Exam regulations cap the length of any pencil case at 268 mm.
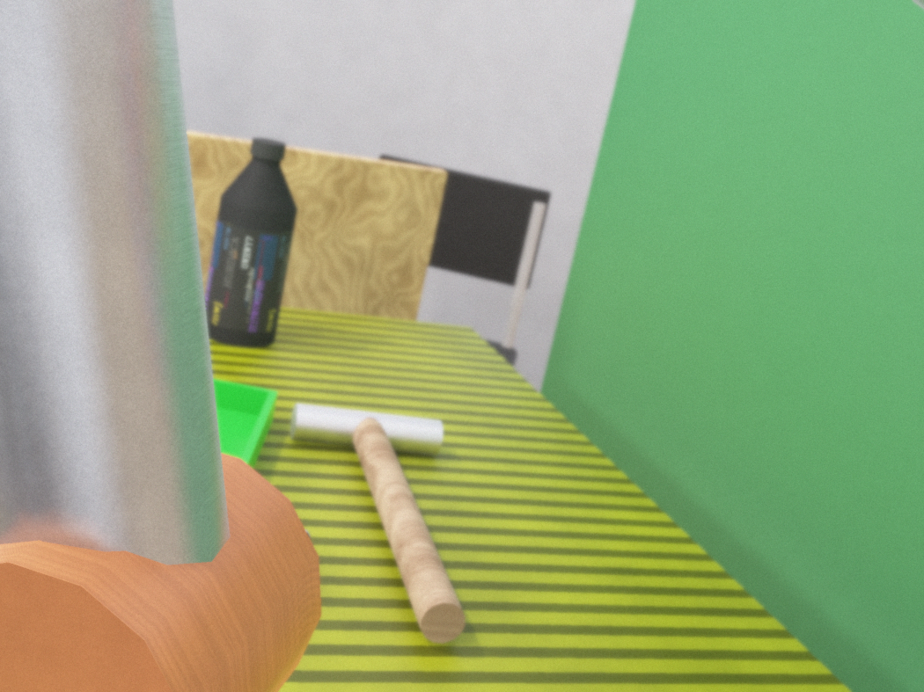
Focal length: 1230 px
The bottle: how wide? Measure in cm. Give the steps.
Distance ≈ 106.9 cm
Edge pixels: (214, 236), (290, 248)
Apparent span = sqrt((290 - 214)^2 + (248 - 236)^2) = 77 px
Actual span = distance * apparent span / focal length = 106.9 * 77 / 1230 = 6.7 cm
